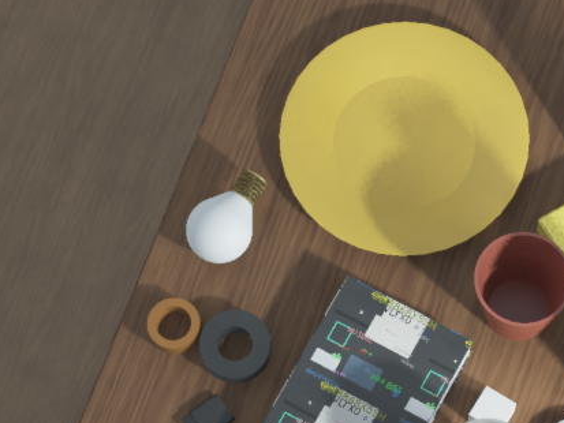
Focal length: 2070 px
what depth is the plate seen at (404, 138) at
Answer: 1.92 m
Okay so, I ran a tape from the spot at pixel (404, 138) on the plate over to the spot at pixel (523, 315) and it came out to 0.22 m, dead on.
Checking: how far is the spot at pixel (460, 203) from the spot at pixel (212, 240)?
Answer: 0.25 m
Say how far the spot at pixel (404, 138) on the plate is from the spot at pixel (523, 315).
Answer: 0.22 m
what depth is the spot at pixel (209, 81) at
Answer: 2.87 m
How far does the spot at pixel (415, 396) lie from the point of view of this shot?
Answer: 1.97 m
